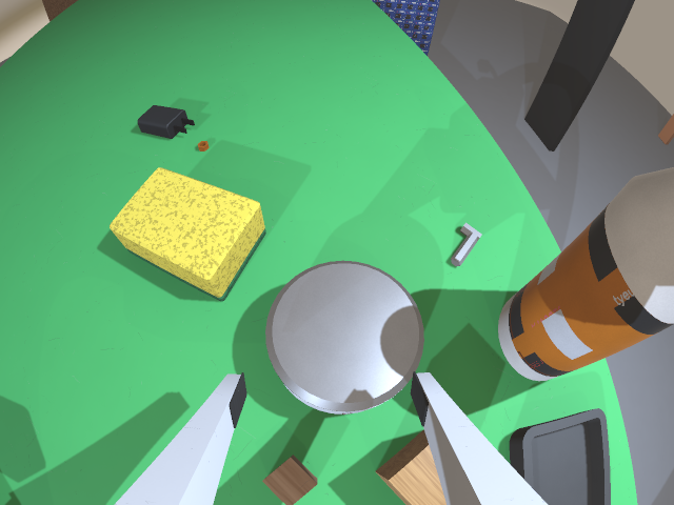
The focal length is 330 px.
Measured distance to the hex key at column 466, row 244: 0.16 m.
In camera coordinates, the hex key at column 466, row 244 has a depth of 0.16 m.
